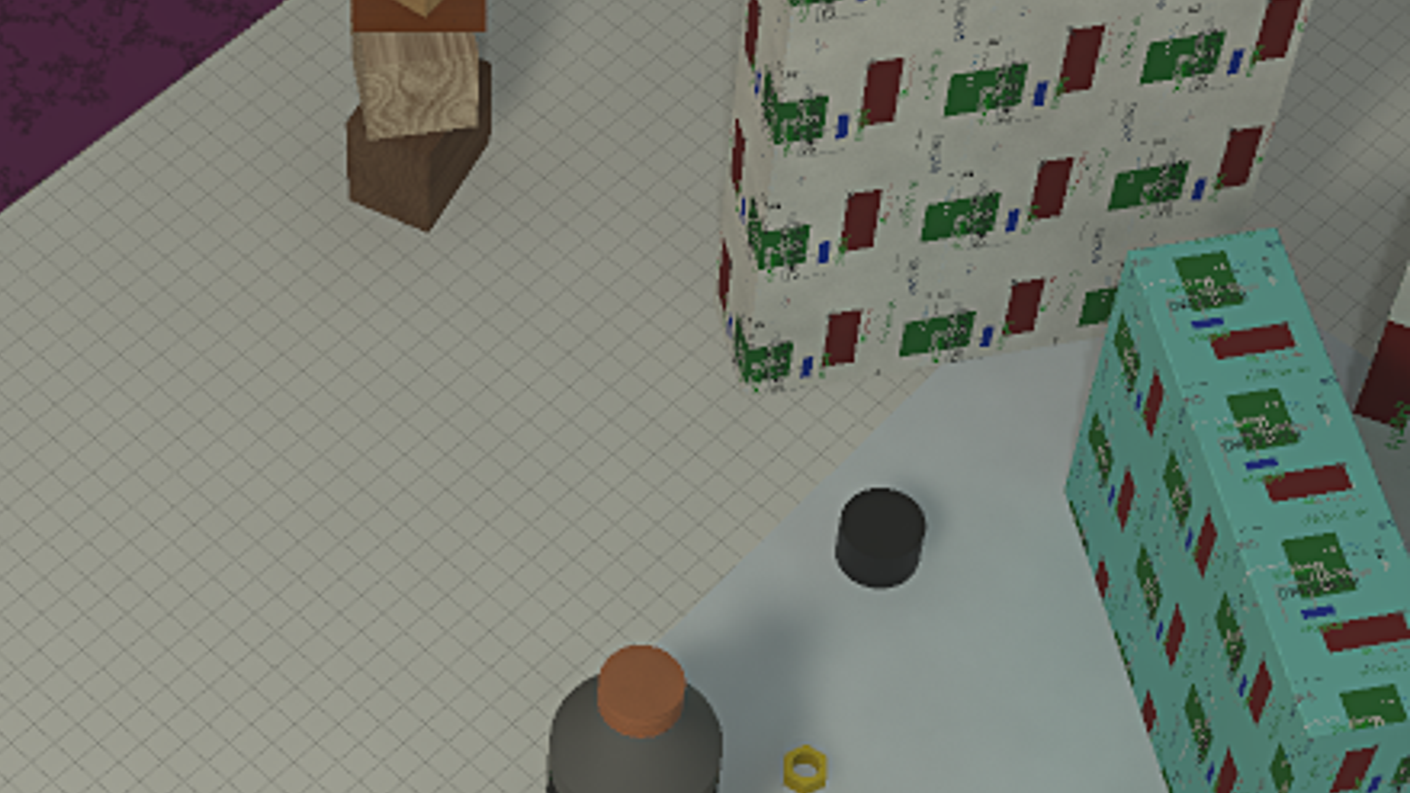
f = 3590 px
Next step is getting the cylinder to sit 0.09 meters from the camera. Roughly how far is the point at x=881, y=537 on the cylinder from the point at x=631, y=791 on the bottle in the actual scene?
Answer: about 0.21 meters
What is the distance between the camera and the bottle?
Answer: about 1.26 meters
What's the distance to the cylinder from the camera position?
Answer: about 1.41 meters
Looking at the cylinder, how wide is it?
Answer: about 0.03 meters
